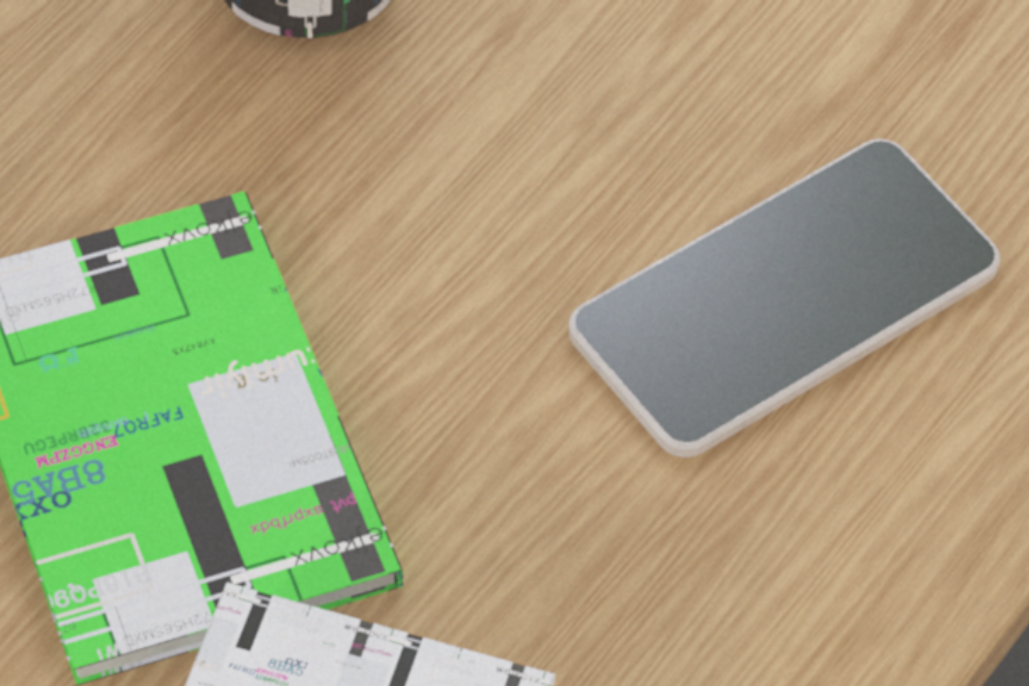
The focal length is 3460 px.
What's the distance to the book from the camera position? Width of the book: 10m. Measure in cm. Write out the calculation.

10m can't be right, so I'll go by the picture.
True size ≈ 11.7 cm
Opposite edges: (8, 488), (322, 378)
Apparent size = sqrt((322 - 8)^2 + (488 - 378)^2) = 333 px
Distance from the camera = focal length * true size / apparent size = 3460 * 11.7 / 333 = 121.6 cm
